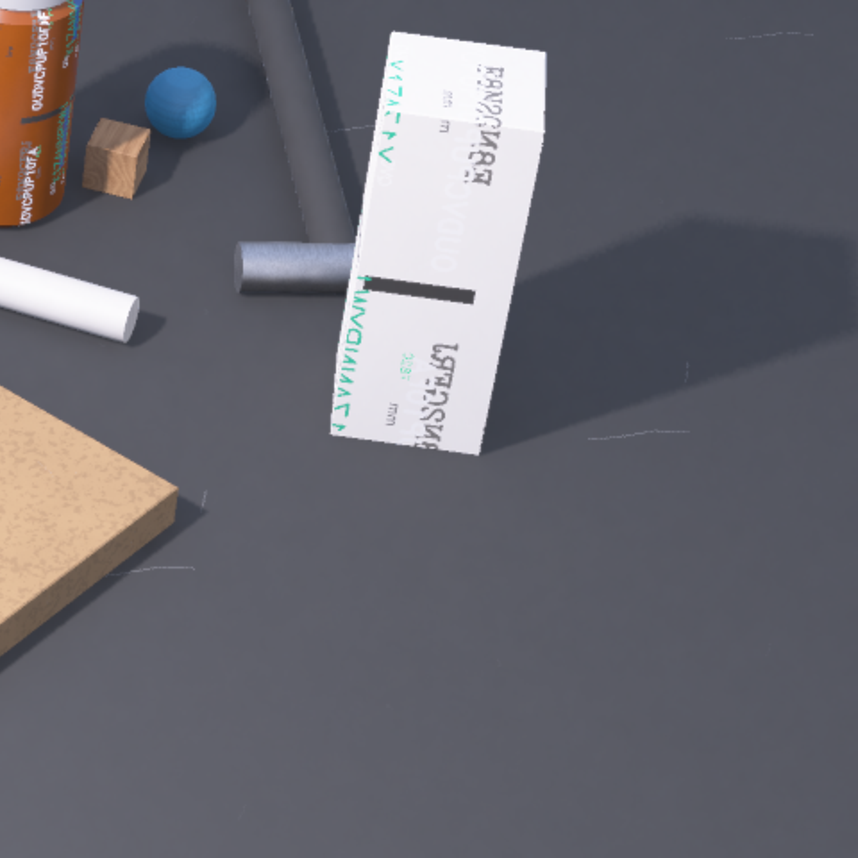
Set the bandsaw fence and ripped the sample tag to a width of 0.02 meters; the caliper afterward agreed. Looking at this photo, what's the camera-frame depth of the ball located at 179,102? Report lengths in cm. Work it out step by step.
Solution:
True size ~ 3.9 cm
Opposite edges: (155, 127), (205, 78)
Apparent size = sqrt((205 - 155)**2 + (127 - 78)**2) = 70 px
Focal length ~ 3650 px
Distance = focal length * true size / apparent size = 3650 * 3.9 / 70 = 203.4 cm
